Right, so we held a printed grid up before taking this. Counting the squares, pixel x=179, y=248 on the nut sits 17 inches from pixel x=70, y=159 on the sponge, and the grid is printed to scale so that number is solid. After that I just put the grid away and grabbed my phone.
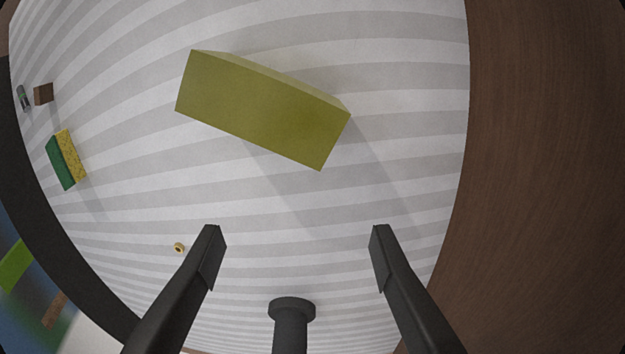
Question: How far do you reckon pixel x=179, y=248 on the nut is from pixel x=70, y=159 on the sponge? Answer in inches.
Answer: 17 inches

